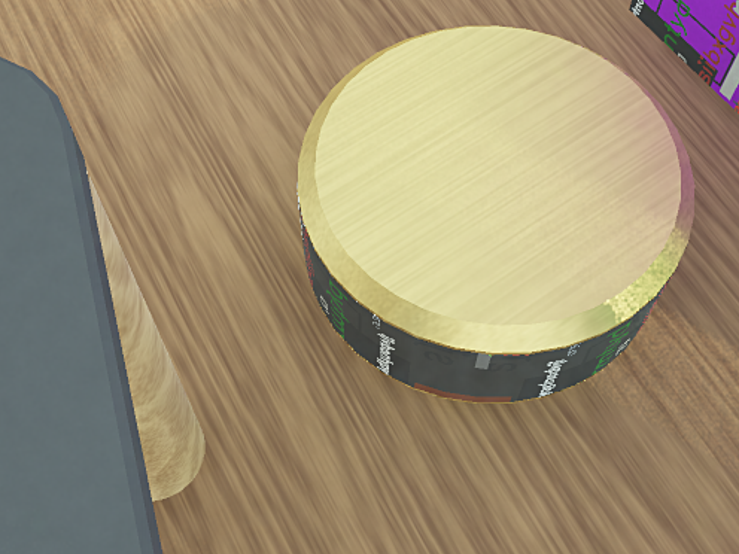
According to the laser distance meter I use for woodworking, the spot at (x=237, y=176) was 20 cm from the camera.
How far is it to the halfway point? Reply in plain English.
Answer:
Going by the figure you gave, it's 10 cm.
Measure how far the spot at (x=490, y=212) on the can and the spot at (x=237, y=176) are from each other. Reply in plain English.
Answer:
6.2 cm
